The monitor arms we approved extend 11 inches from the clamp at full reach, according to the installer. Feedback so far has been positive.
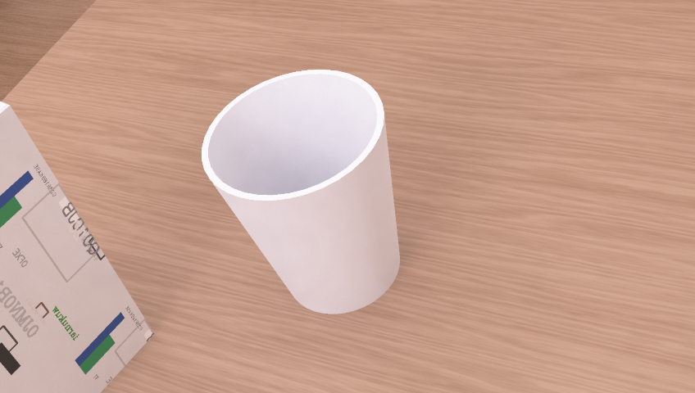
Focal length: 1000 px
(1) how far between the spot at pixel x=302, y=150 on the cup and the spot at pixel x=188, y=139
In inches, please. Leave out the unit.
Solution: 5.3
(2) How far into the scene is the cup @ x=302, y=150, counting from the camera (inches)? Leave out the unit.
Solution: 19.1
